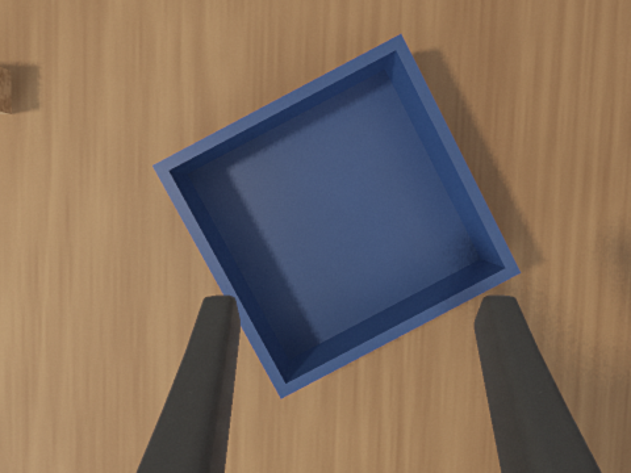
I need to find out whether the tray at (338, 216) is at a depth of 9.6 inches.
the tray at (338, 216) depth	10.4 inches
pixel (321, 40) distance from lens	10.3 inches
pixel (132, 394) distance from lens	10.8 inches
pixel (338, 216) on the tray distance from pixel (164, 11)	5 inches
